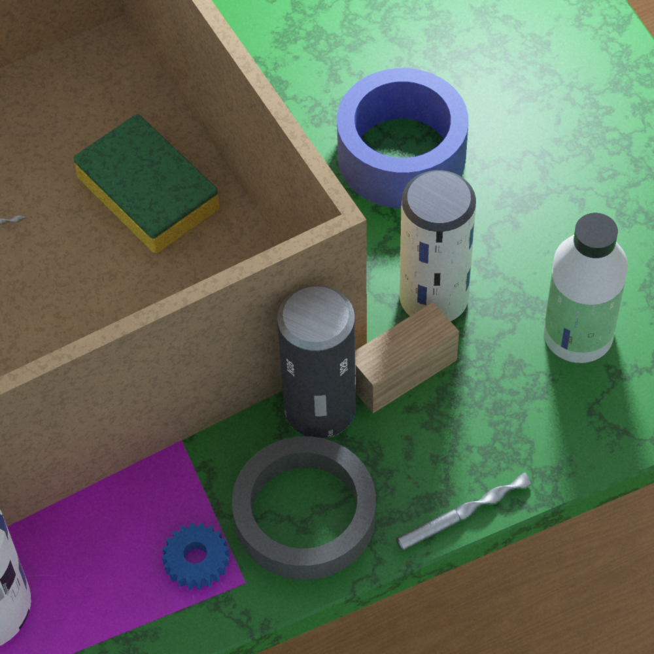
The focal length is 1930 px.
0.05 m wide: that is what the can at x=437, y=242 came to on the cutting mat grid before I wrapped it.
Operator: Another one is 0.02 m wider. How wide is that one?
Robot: 0.07 m
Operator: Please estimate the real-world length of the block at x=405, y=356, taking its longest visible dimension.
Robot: 0.08 m
